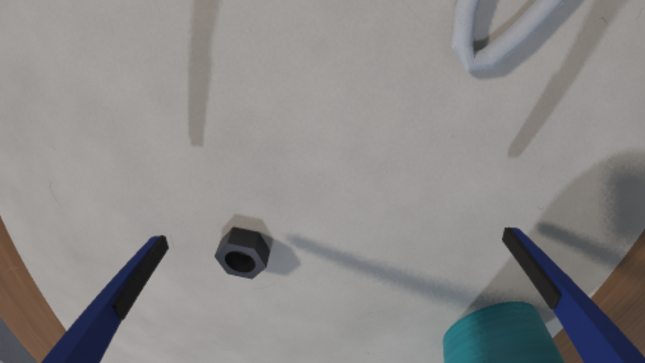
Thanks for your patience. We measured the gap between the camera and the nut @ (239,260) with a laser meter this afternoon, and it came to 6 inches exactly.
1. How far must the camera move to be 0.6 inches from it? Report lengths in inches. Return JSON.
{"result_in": 5.4}
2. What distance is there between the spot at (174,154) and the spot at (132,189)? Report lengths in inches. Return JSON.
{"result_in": 1.3}
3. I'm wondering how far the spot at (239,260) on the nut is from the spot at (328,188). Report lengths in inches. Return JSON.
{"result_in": 2.2}
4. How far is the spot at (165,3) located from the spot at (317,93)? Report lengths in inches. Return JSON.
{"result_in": 2.4}
